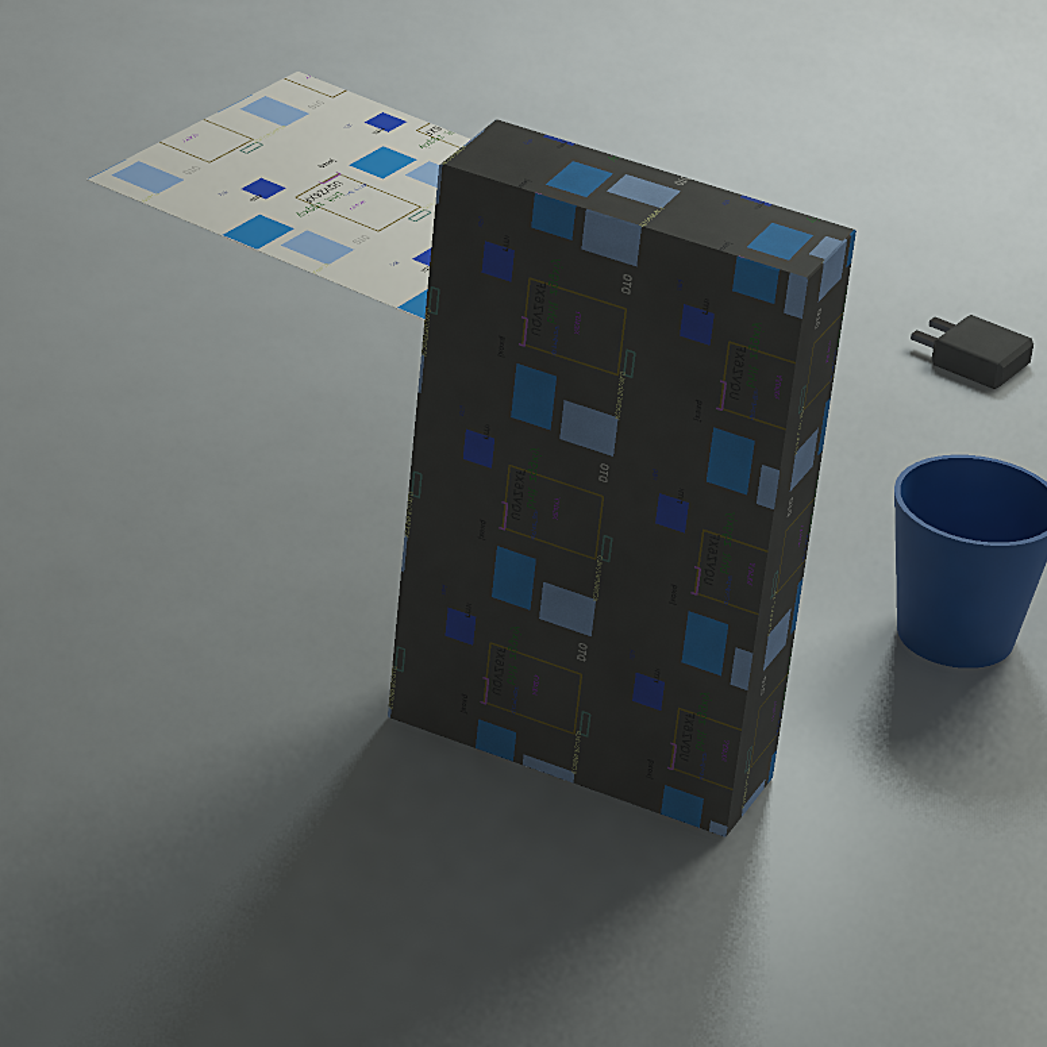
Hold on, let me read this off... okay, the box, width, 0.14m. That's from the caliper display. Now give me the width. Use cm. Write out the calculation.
Actual size = 14.0 cm, as given
There's nothing to calculate: the width is 14.0 cm.
